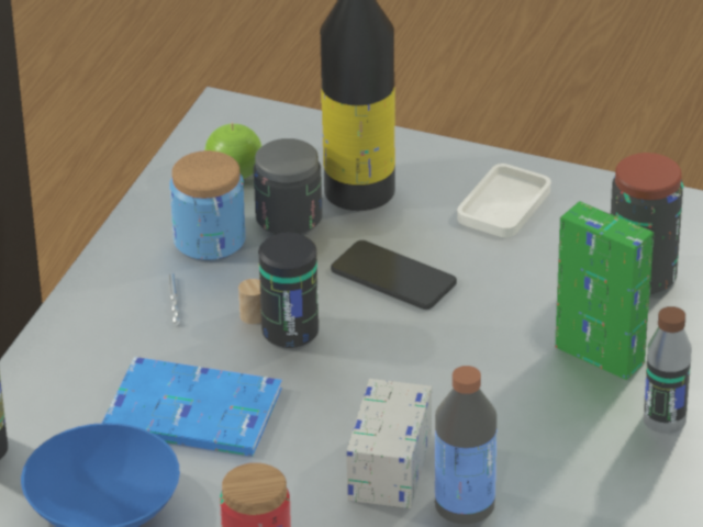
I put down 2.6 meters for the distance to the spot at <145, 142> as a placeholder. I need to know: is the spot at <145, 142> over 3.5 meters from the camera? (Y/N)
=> Y.
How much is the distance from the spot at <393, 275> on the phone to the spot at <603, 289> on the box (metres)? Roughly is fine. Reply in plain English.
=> Roughly 0.3 meters in a straight line.
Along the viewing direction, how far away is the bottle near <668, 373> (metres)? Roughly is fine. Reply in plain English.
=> 3.1 meters, roughly.
